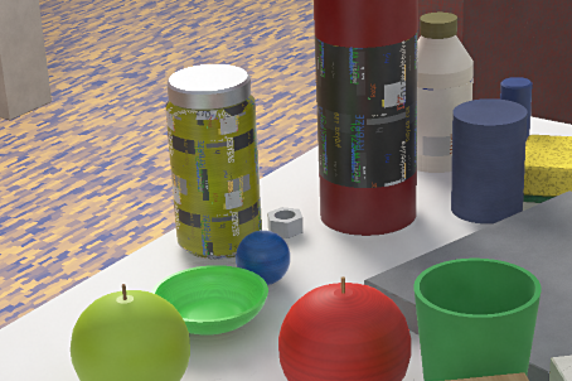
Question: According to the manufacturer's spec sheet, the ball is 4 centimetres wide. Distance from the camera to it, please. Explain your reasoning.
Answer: True size: about 4.0 cm, as given
Endpoints: (241, 241), (287, 268)
Apparent size = sqrt((287 - 241)^2 + (268 - 241)^2) = 53 px
Focal length: about 1380 px
Depth = focal length * true size / apparent size = 1380 * 4.0 / 53 = 104.2 cm
